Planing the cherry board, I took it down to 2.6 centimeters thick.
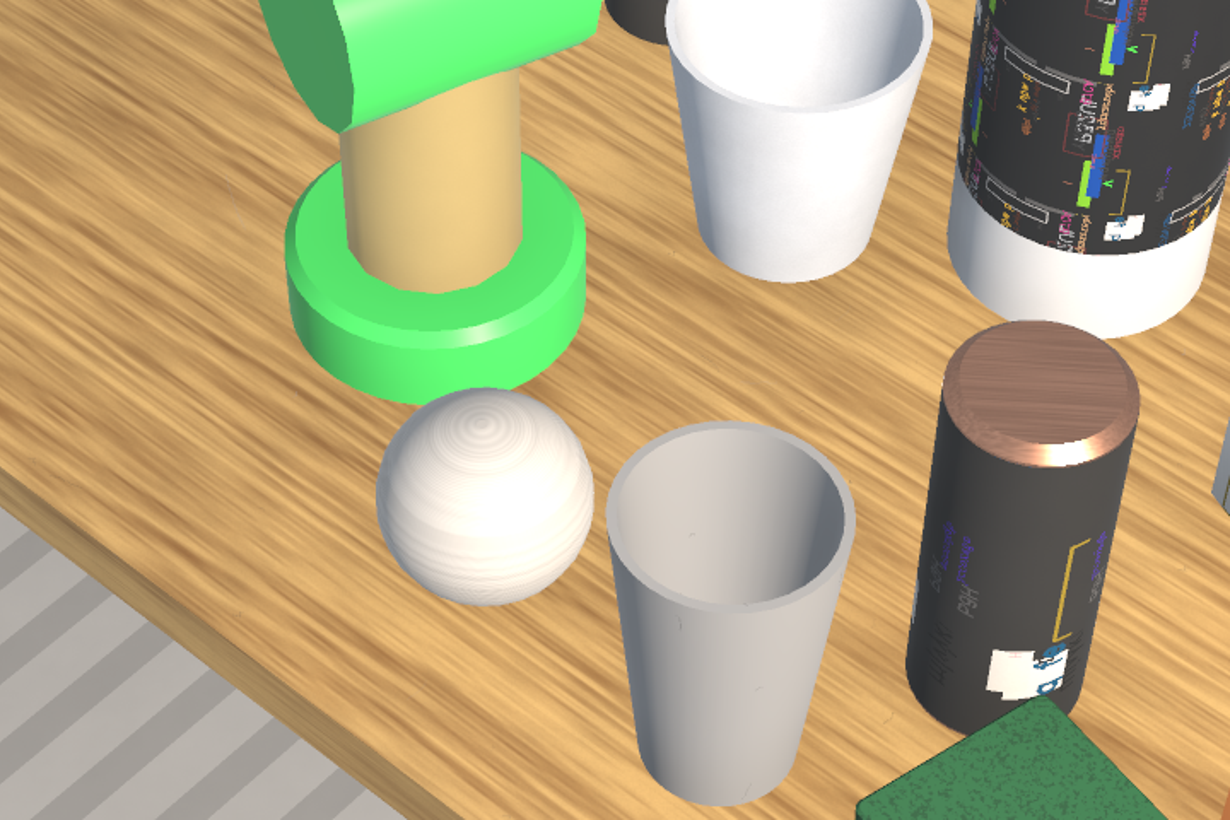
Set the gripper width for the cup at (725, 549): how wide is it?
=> 6.1 centimeters
